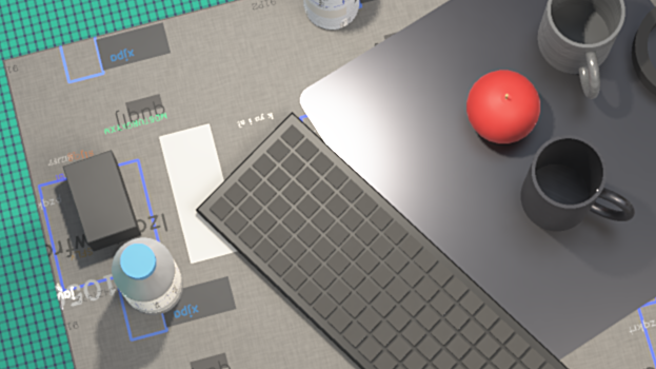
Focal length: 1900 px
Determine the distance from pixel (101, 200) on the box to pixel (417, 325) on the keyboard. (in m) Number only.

0.31

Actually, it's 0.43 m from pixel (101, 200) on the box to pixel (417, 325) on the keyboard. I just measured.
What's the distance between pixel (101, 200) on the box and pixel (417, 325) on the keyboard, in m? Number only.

0.43

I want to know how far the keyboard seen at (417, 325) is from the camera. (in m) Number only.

2.41

